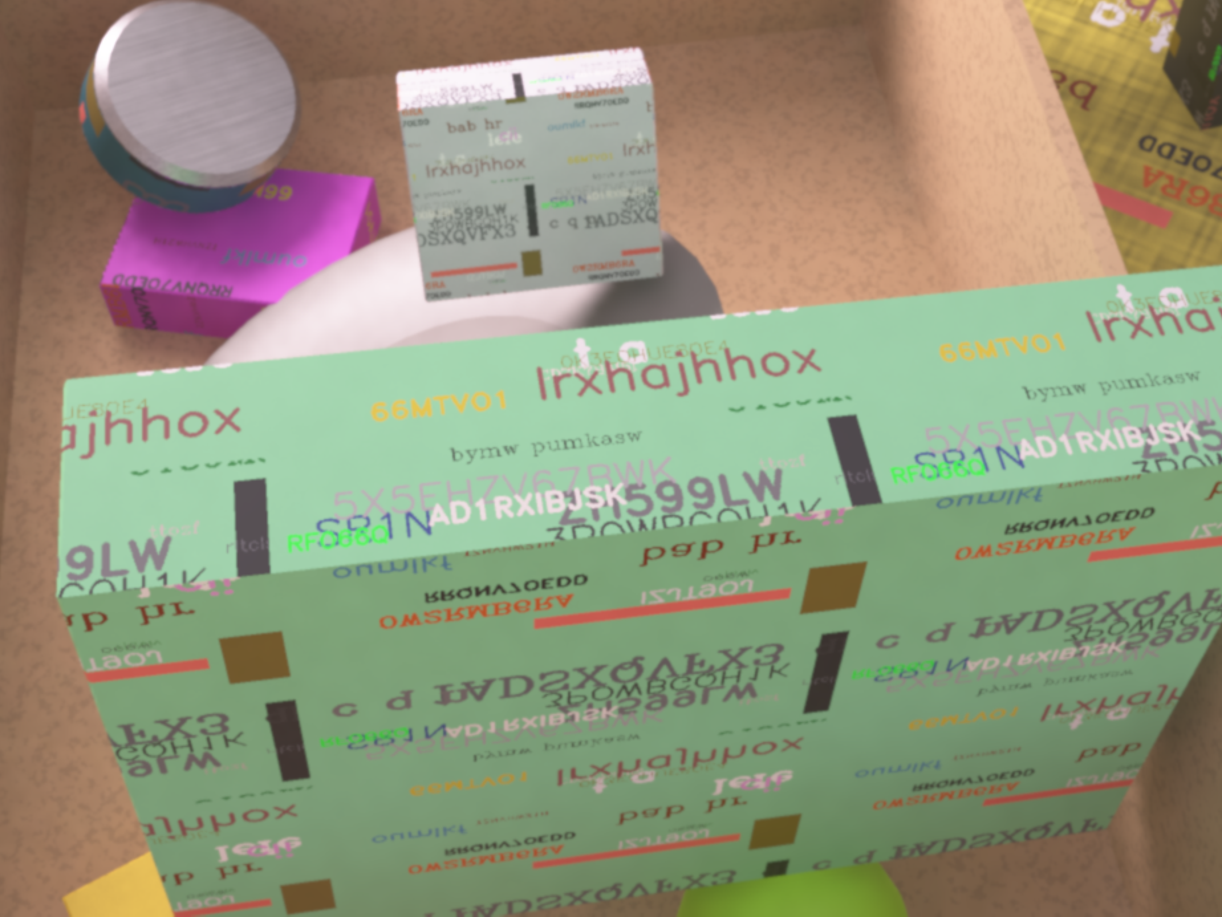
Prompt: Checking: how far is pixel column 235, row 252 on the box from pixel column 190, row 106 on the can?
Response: ~6.2 cm.

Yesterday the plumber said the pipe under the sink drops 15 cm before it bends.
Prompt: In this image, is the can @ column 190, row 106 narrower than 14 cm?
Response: Yes.

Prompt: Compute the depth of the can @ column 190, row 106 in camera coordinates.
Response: ~74.7 cm.

